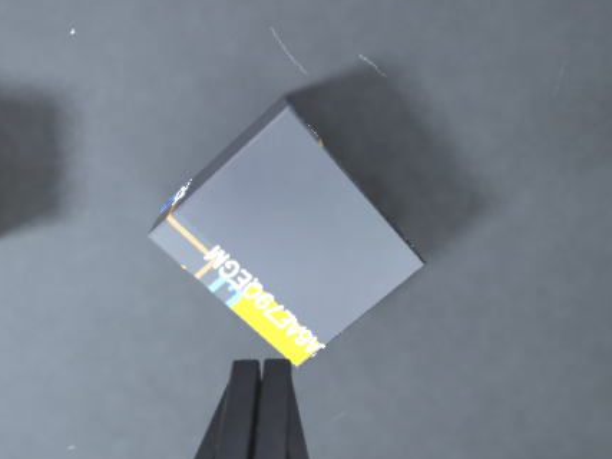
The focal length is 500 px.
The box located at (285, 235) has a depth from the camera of 14.5 centimetres.
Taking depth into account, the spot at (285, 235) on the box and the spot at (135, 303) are 7.1 centimetres apart.
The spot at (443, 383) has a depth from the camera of 20.9 centimetres.
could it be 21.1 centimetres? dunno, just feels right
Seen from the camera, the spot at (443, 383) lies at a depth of 20.9 centimetres.
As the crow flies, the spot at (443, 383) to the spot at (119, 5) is 18.3 centimetres.
